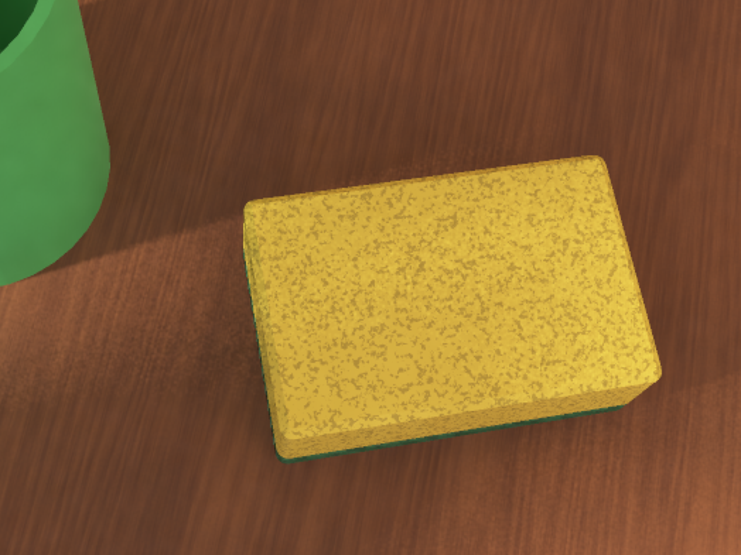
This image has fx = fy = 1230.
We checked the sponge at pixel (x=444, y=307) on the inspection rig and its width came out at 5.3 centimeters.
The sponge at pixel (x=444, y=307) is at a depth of 24.3 centimeters.
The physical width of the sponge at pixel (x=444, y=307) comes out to 5.3 centimeters.
